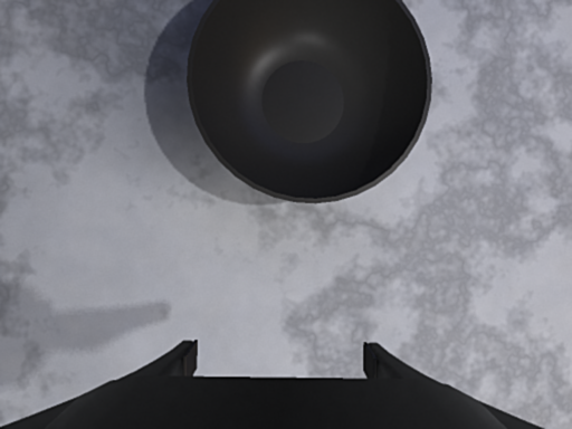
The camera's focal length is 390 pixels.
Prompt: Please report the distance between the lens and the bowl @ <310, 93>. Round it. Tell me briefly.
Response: It's 28 centimeters away.

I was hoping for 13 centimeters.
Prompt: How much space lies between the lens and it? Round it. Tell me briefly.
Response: 28 centimeters, roughly.

